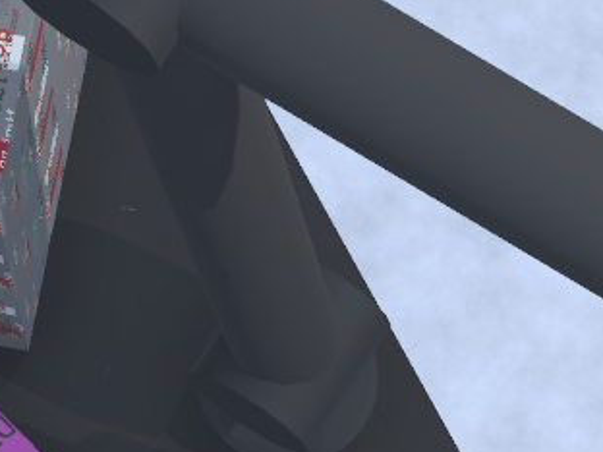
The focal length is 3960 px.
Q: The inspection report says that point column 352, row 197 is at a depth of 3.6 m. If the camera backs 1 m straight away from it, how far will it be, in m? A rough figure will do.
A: Going by the figure you gave, it's 4.6 m.
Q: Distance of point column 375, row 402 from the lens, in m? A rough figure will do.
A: That's 2.4 m.
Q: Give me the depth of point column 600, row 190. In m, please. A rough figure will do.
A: The depth is 1.7 m.
